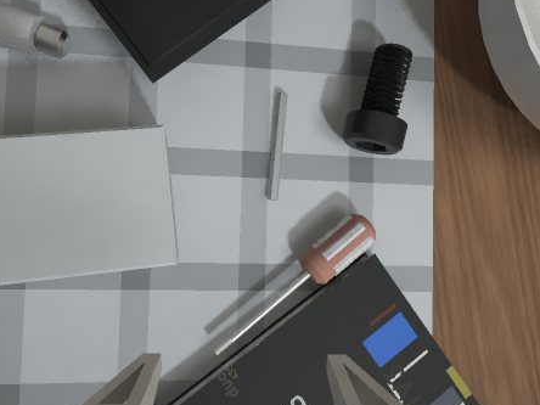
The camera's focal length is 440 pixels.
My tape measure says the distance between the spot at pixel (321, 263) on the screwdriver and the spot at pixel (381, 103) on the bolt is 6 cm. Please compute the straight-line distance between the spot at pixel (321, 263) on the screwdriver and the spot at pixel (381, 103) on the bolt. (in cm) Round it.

6 cm

